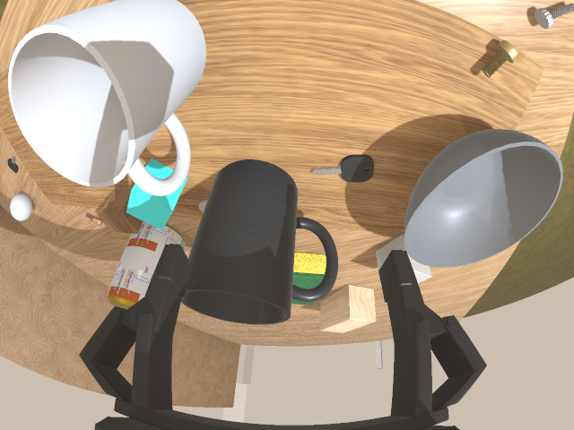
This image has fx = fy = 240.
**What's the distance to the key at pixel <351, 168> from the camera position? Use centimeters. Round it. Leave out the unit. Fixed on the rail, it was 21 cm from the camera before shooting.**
21

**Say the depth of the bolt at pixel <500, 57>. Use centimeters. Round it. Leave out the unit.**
10

